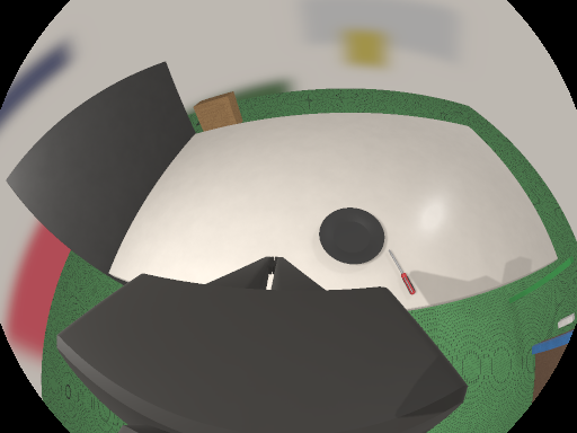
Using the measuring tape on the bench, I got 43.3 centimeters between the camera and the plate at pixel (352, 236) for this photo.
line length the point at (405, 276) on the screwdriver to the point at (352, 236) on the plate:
15.7 centimeters
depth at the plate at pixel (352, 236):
43.3 centimeters
